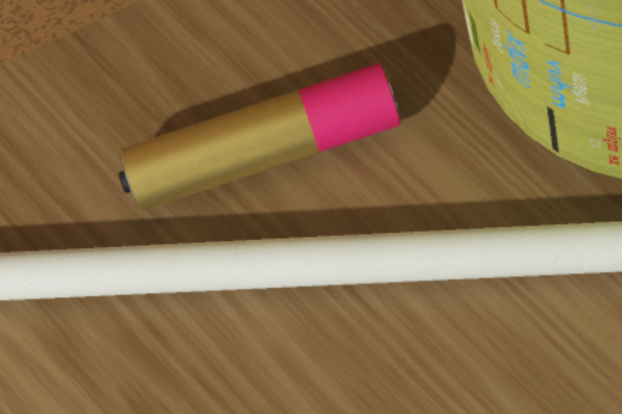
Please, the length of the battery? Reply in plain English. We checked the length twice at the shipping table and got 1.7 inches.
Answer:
The true length of the battery, not its pixel size, is 1.7 inches.
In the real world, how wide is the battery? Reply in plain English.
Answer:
The physical width of the battery comes out to 0.4 inches.
